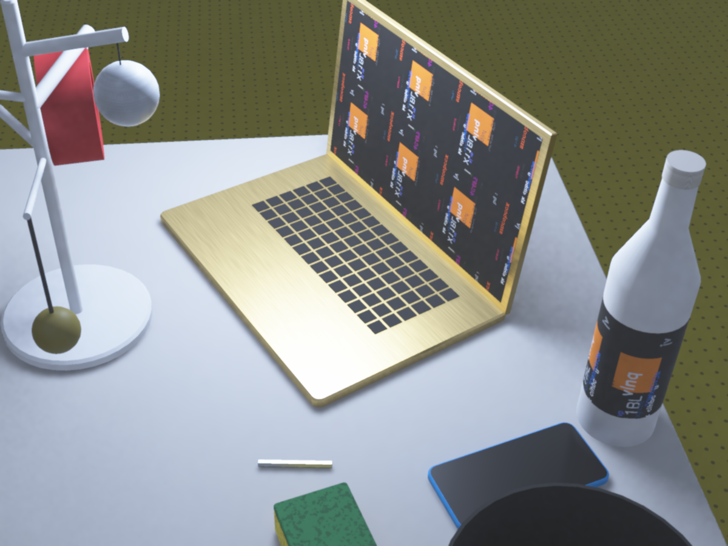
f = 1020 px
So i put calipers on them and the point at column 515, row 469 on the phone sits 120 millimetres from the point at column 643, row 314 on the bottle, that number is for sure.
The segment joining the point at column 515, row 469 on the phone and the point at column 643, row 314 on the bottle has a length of 120 millimetres.
